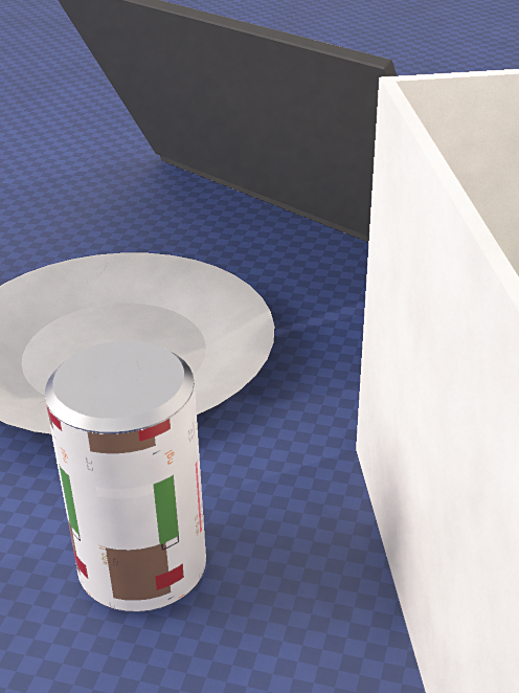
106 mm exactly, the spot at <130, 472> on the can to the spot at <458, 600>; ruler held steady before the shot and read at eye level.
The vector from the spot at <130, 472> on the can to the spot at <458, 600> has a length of 106 mm.
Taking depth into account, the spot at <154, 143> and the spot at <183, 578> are 380 mm apart.
